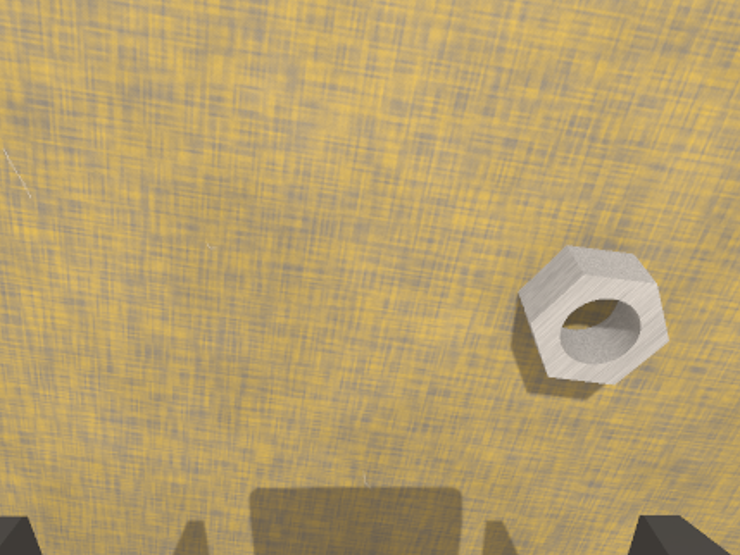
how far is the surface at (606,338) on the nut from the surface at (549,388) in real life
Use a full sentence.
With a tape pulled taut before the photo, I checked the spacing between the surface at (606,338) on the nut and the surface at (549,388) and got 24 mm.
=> The vector from the surface at (606,338) on the nut to the surface at (549,388) has a length of 24 mm.
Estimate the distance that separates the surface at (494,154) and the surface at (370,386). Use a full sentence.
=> As the crow flies, the surface at (494,154) to the surface at (370,386) is 71 mm.
